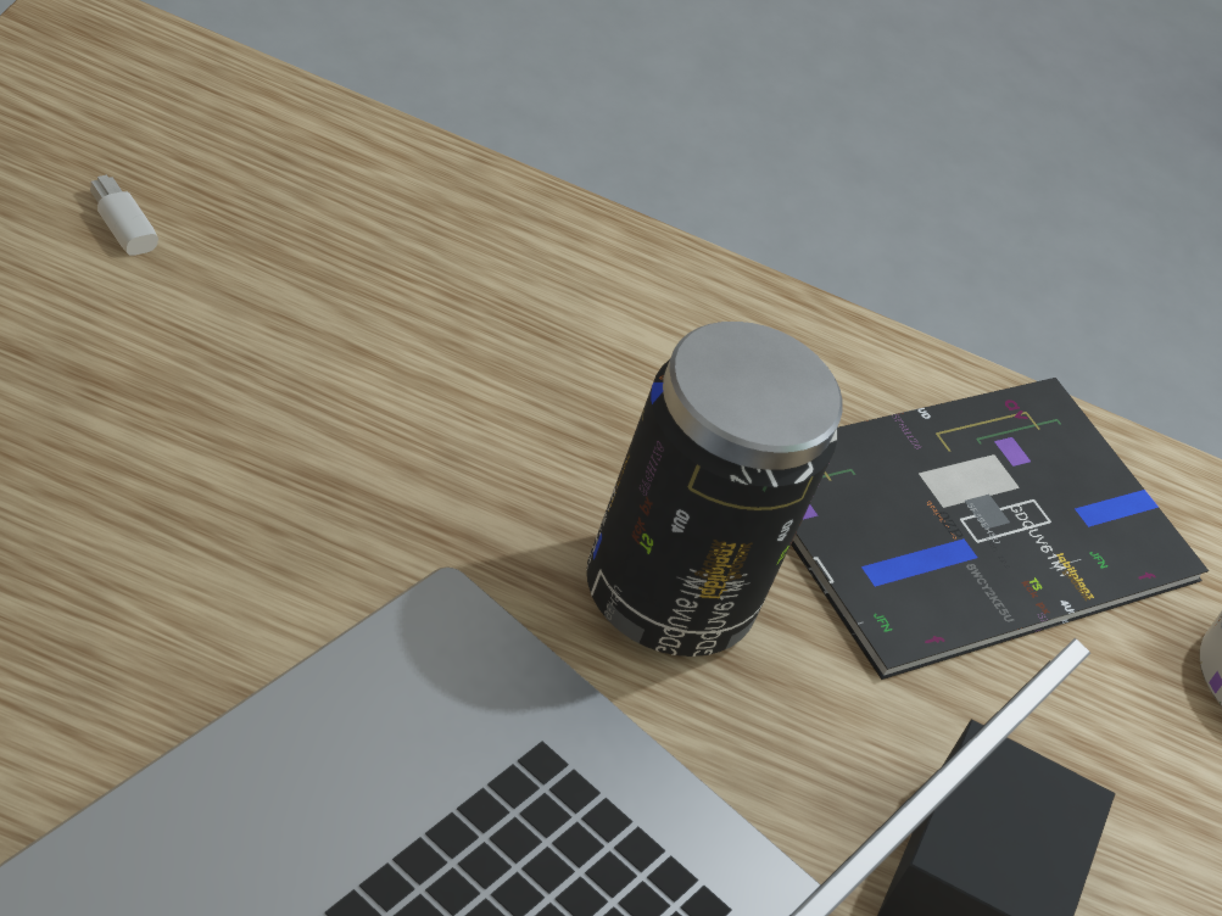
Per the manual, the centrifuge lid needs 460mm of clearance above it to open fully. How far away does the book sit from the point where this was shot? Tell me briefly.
It's roughly 1111mm from the lens.
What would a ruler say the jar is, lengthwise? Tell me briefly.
Around 160mm long.
